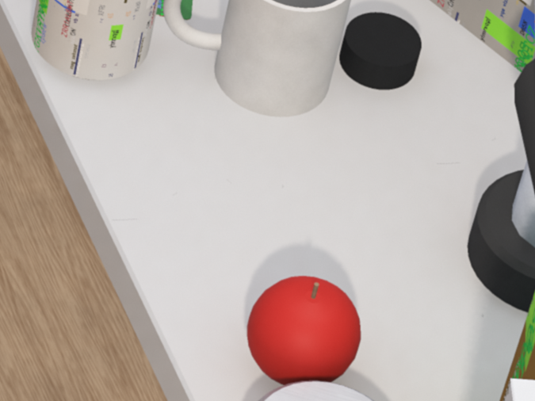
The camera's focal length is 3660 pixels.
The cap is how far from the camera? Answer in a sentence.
I'd estimate 214cm.
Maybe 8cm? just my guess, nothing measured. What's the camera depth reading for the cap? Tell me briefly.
About 214cm.
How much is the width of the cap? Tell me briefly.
Around 5cm across.
